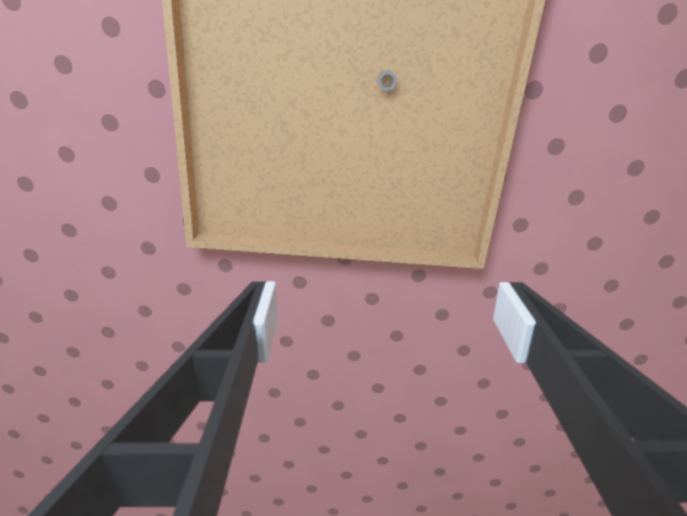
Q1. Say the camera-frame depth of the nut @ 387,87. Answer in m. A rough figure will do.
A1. I'd say 0.23 m.

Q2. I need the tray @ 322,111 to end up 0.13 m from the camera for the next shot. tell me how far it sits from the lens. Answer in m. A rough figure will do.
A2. I'd say 0.25 m.

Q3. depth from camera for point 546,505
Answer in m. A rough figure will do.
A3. 0.39 m, roughly.

